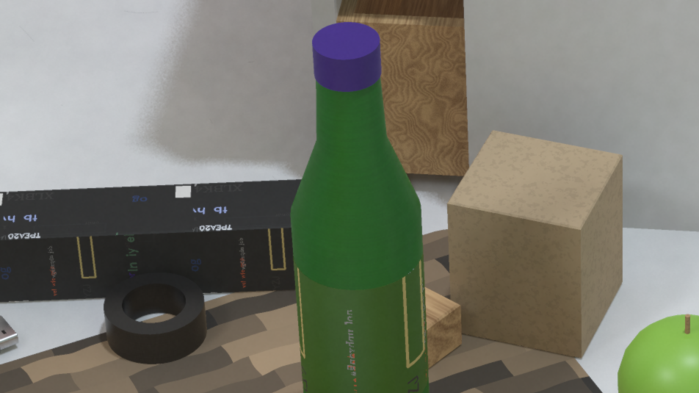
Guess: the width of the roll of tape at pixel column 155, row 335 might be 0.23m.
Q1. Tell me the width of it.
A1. 0.05m.

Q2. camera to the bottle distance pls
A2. 1.55m.

